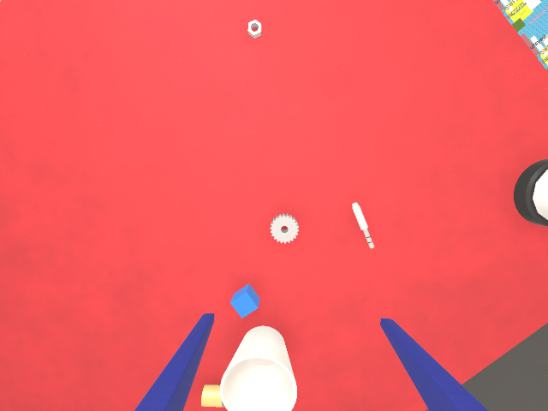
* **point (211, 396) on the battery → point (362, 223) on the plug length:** 33 centimetres
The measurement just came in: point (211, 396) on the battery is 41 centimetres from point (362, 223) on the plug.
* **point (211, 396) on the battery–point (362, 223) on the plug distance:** 41 centimetres
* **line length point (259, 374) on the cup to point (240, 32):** 58.7 centimetres
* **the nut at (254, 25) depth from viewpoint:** 40.2 centimetres
